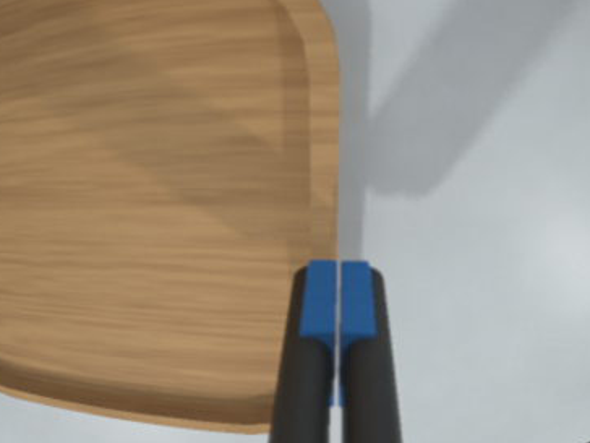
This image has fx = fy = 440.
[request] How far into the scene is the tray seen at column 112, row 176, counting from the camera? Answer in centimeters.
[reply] Looks like 13.3cm.
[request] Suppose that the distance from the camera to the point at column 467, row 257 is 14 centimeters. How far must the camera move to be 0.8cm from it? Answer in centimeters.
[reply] That comes to 13.2cm.
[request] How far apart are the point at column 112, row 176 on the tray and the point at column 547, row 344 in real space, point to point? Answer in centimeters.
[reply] 17.8cm
